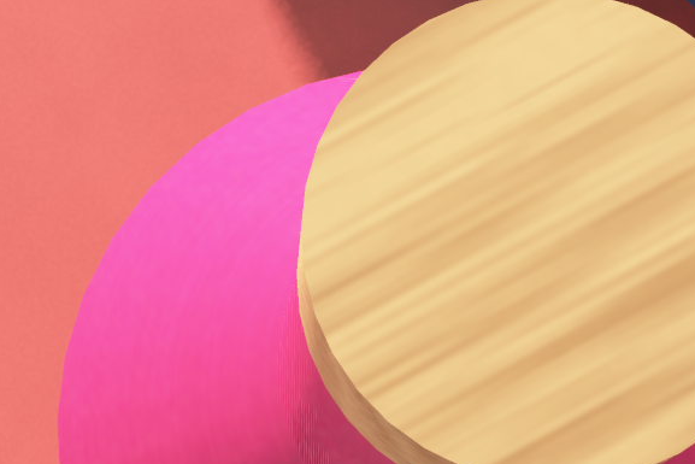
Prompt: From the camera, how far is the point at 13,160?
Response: Depth: 46.7 centimeters.

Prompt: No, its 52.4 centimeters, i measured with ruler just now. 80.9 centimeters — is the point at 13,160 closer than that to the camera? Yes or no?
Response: Yes.

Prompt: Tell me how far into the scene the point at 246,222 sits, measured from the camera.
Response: 27.5 centimeters.

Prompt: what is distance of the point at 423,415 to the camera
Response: The depth is 17.8 centimeters.

